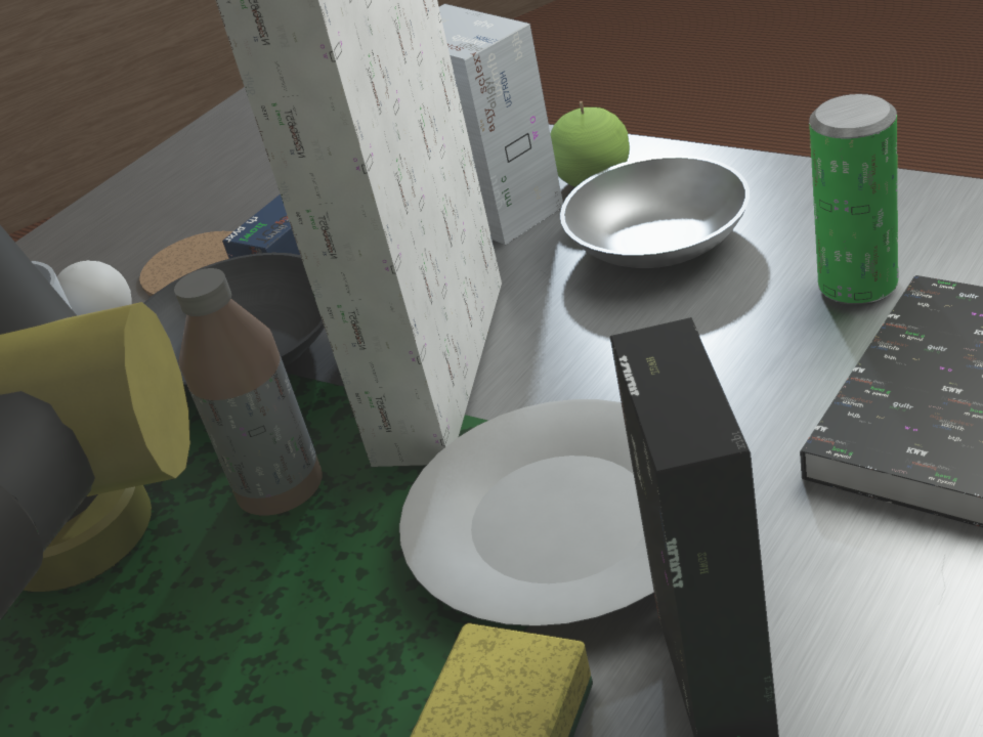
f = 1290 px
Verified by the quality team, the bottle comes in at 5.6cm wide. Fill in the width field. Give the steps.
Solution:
Actual span ≈ 5.6 cm, as given
So the width is 5.6 cm.
